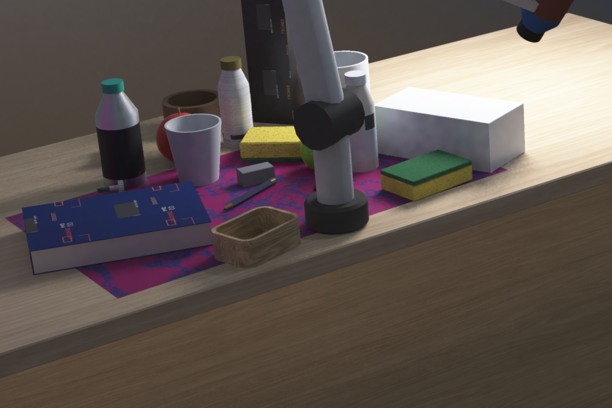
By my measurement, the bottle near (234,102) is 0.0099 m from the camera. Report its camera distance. 0.0099 m can't be right. It looks like about 2.22 m.
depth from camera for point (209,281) approximately 1.82 m
